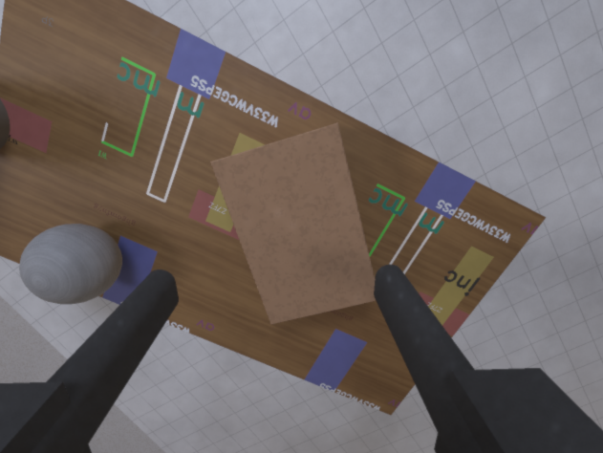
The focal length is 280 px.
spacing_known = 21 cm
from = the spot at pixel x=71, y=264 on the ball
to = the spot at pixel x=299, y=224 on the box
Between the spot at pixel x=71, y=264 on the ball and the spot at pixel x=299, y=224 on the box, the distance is 21 cm.
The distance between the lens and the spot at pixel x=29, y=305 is 35 cm.
